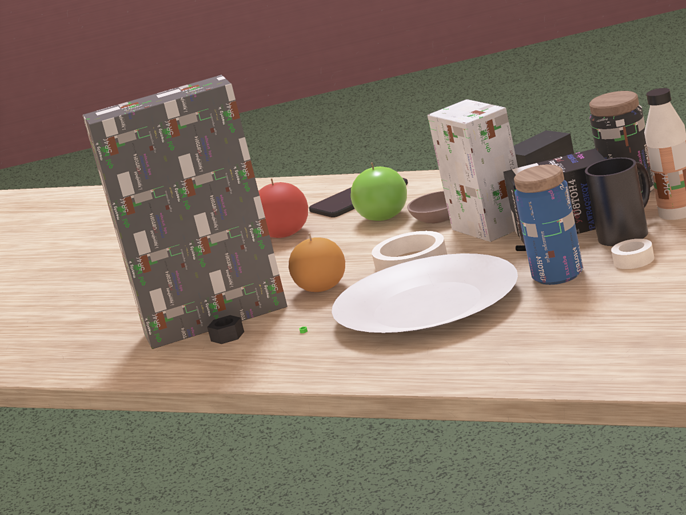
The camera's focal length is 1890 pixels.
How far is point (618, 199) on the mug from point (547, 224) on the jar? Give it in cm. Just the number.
13
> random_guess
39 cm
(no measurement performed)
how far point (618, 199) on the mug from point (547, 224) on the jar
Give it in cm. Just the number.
13
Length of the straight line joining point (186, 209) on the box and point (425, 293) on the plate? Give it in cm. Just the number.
32
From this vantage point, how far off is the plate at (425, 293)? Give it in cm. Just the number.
238
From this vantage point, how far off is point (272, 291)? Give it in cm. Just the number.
245
